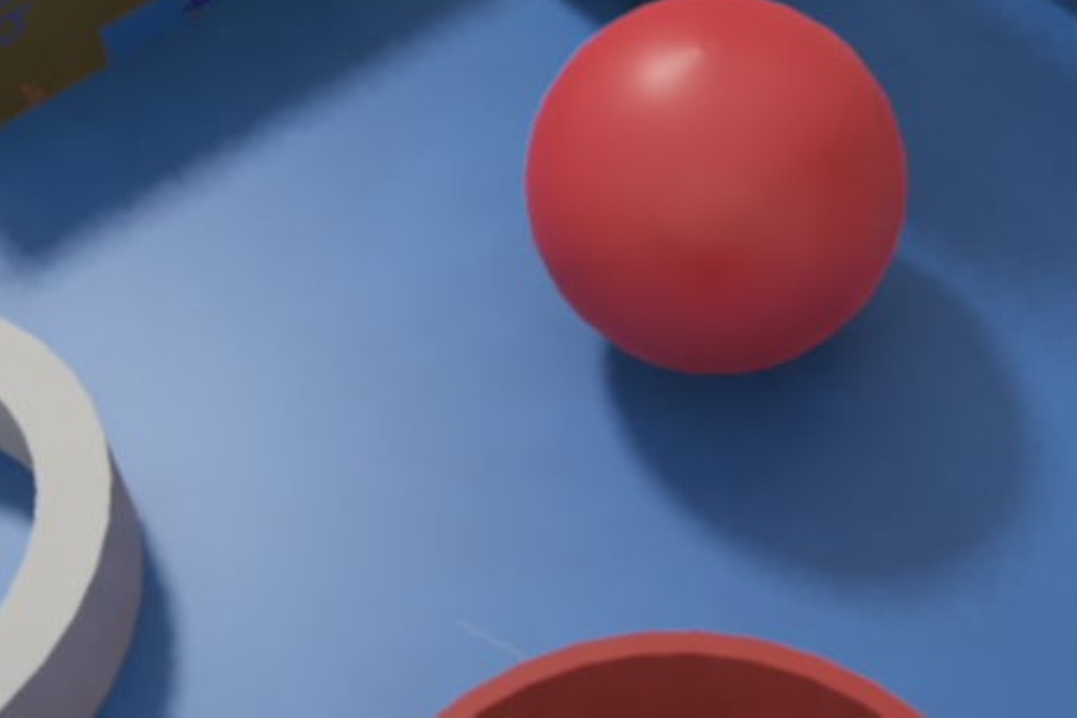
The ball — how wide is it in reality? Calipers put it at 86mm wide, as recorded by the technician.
86mm
